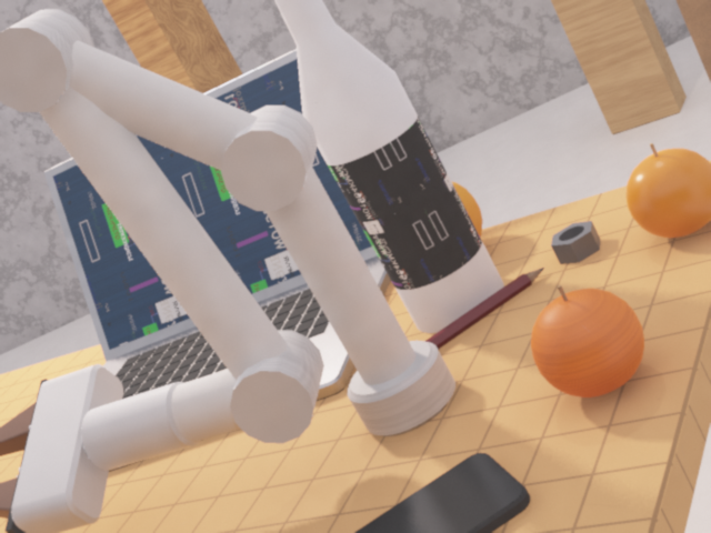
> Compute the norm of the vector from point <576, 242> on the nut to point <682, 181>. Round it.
About 0.1m.
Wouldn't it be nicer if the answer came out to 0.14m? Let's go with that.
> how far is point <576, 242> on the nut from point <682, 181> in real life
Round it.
About 0.1m.
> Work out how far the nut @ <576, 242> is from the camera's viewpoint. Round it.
About 0.86m.
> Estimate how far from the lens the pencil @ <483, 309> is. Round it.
About 0.86m.
